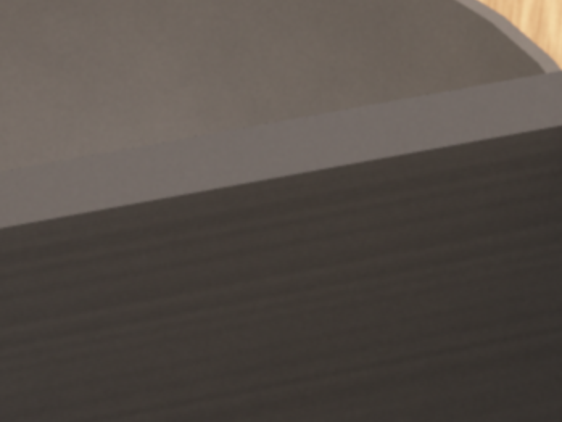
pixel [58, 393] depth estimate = 42.3 centimetres
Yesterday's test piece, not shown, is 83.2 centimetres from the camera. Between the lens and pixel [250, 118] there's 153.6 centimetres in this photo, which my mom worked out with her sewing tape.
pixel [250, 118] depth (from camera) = 153.6 centimetres
